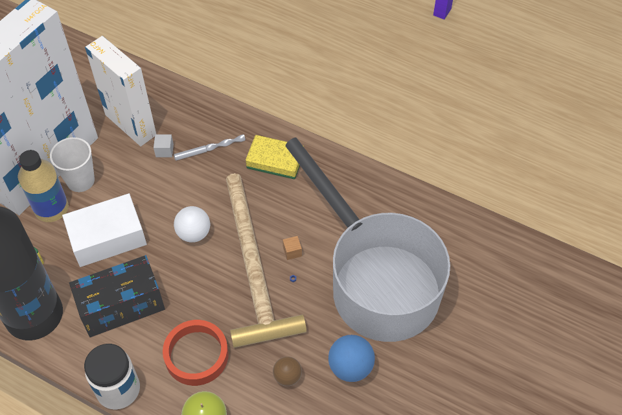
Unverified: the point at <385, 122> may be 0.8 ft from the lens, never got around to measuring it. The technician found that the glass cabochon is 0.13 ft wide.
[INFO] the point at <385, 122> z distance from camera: 7.9 ft.
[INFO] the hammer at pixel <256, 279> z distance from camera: 4.5 ft.
